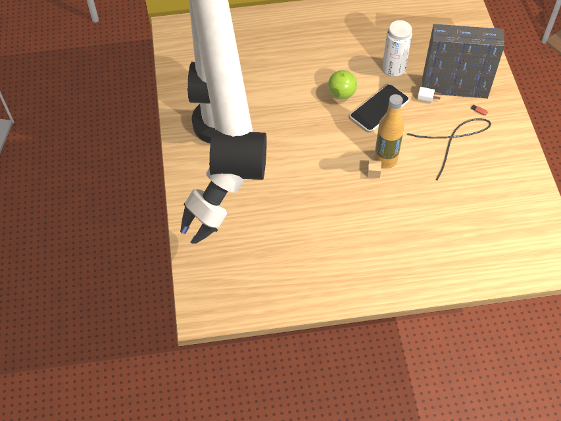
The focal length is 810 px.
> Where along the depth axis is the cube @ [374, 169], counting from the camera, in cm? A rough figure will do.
200
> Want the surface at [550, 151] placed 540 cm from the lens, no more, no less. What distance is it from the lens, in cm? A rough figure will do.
311
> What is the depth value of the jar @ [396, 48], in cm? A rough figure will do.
210
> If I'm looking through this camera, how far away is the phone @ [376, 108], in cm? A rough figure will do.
213
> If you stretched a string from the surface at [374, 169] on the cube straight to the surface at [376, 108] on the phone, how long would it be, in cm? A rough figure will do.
21
